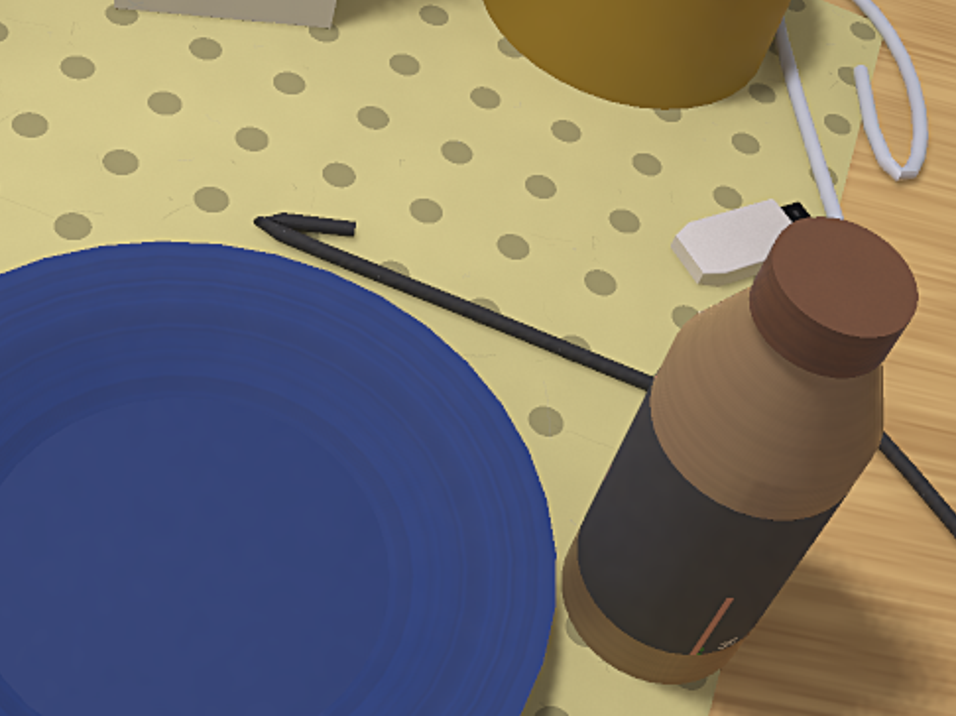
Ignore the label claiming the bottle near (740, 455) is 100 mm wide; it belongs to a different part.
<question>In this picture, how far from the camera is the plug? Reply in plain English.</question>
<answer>486 mm or so.</answer>
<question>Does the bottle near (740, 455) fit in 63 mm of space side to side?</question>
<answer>yep</answer>
